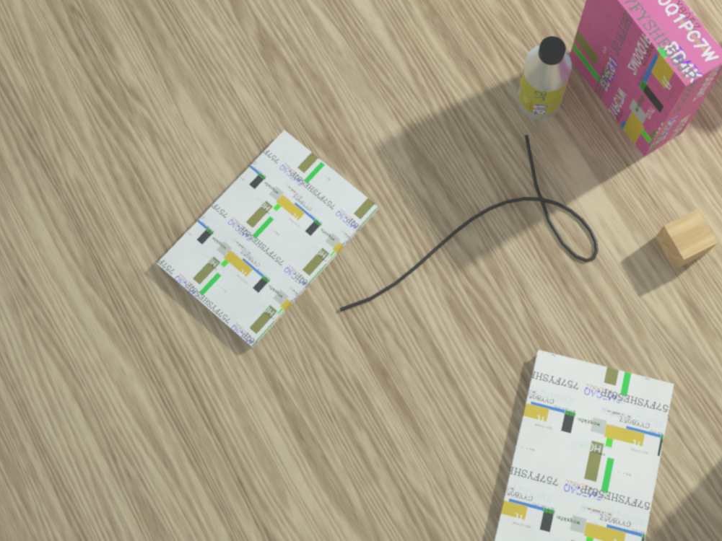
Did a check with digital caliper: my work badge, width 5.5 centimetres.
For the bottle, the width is 5.3 centimetres.
